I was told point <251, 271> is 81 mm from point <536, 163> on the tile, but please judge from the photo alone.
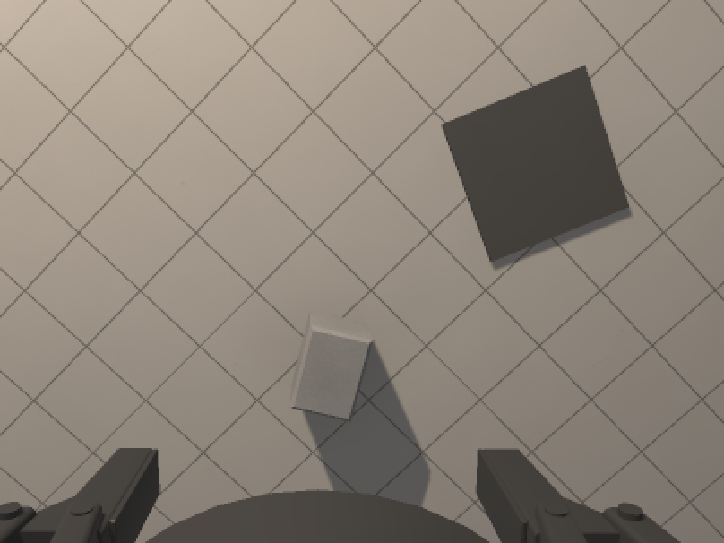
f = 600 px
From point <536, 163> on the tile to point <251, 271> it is 135 mm.
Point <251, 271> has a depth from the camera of 269 mm.
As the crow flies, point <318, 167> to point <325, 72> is 40 mm.
